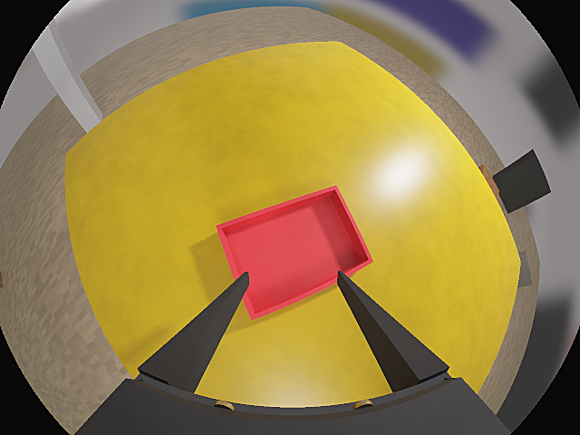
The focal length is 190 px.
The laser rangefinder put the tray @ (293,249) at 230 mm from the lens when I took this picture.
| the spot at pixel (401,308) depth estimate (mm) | 228 |
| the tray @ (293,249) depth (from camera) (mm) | 230 |
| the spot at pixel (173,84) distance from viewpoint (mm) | 302 |
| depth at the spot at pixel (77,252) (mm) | 168 |
